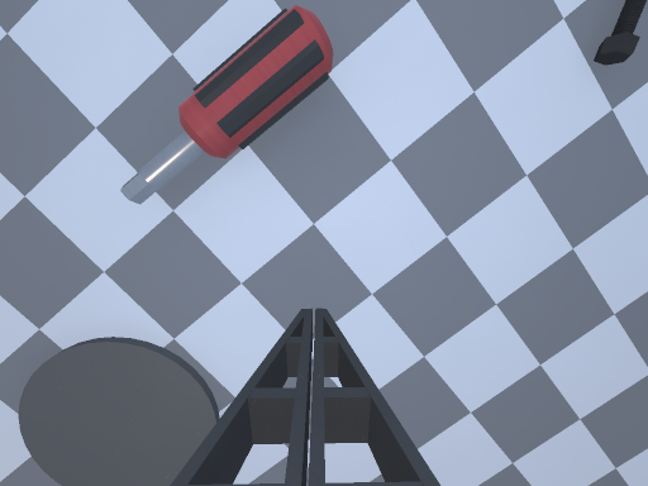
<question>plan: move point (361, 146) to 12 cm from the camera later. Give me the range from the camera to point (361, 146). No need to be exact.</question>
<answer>~11 cm</answer>
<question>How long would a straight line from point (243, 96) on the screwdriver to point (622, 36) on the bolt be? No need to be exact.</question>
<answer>~14 cm</answer>
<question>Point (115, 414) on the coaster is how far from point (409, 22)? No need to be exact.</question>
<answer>~21 cm</answer>
